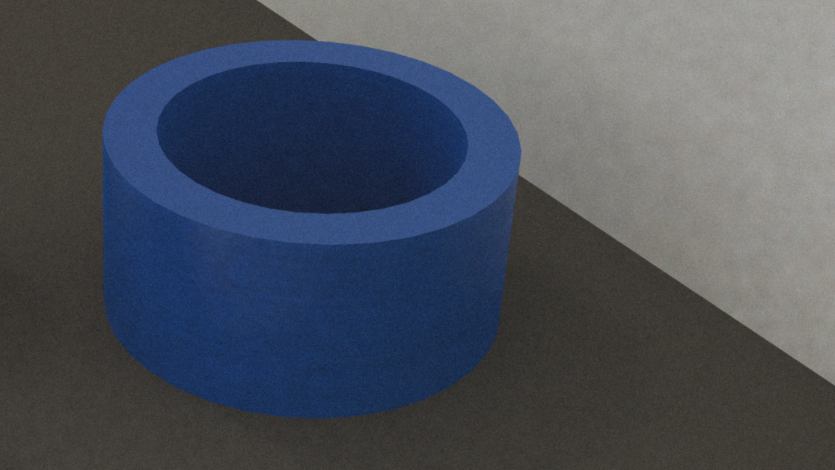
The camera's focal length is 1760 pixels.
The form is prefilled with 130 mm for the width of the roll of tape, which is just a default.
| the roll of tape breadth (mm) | 97 |
